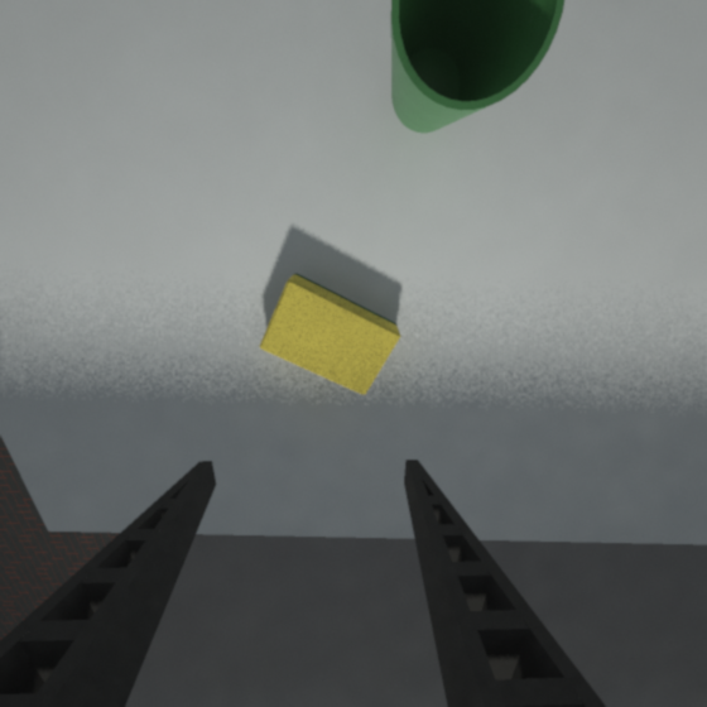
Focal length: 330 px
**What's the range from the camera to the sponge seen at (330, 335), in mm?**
253

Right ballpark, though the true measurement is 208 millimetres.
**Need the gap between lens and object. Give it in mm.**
208

